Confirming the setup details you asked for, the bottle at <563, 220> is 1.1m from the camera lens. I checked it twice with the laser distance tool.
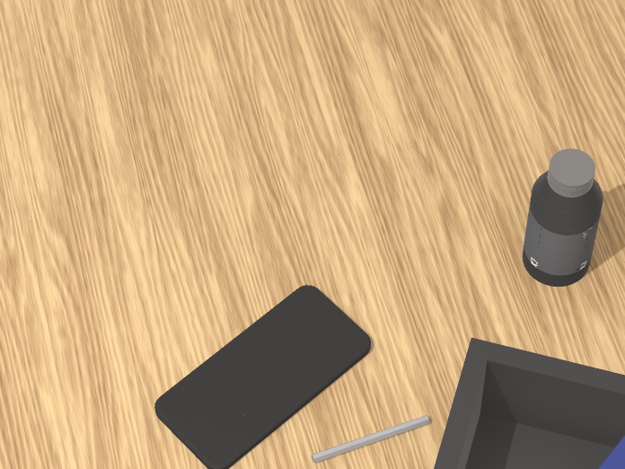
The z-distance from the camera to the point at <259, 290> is 1.167m.
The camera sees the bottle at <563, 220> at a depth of 1.1m.
